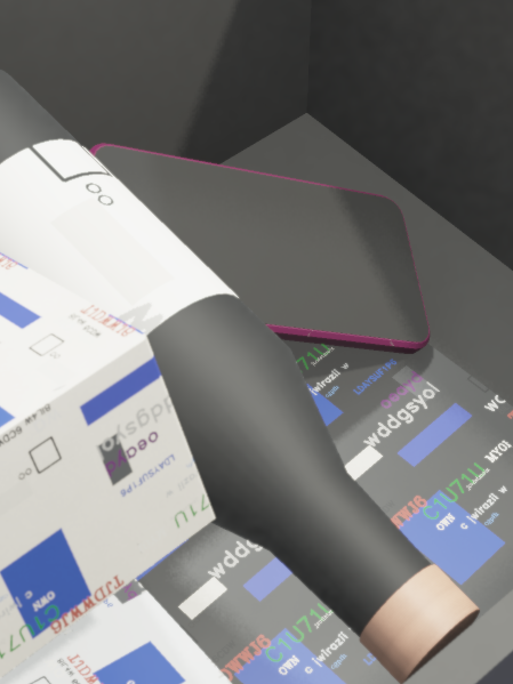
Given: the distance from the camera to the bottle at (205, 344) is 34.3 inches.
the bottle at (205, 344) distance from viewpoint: 34.3 inches
